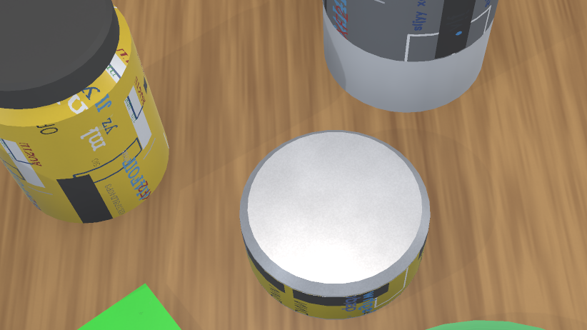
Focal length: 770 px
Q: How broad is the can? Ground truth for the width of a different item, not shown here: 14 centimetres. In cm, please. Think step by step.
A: Distance ≈ 33.8 cm
Endpoints: (241, 224), (428, 224)
Size in the image = 428 - 241 = 187 px
Physical size = distance * size in the image / focal length = 33.8 * 187 / 770 = 8.2 cm
